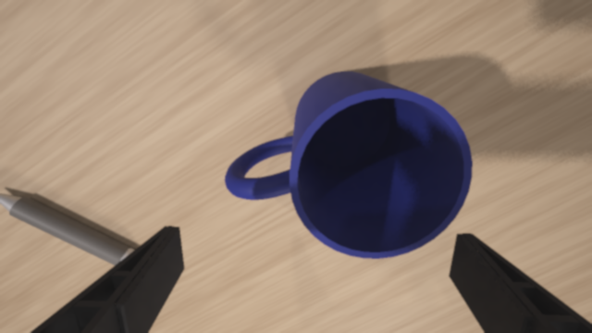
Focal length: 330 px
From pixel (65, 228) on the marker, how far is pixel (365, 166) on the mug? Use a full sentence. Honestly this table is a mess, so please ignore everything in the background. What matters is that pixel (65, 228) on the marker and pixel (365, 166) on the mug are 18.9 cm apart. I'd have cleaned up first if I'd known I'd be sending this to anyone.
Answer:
A straight line from pixel (65, 228) on the marker to pixel (365, 166) on the mug would be 18.9 cm long.
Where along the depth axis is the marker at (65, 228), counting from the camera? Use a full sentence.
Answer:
The marker at (65, 228) has a depth from the camera of 20.8 cm.
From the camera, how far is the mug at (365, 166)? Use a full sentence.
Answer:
Measured from the camera, the mug at (365, 166) is 19 cm away.
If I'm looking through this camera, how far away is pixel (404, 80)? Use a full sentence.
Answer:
Along the camera's viewing axis, pixel (404, 80) is 18.7 cm out.
